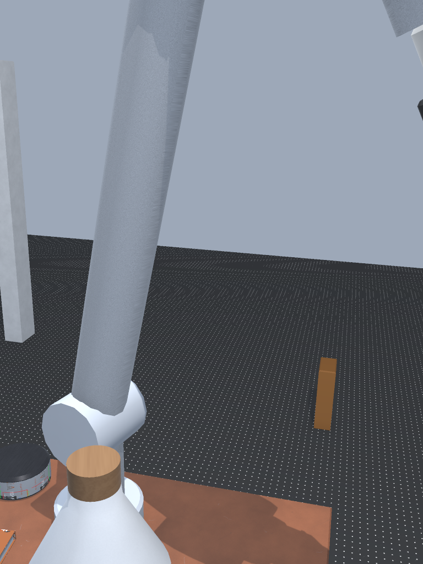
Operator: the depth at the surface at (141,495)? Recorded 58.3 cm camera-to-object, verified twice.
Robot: 58.3 cm
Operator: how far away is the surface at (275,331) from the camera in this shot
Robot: 279 cm
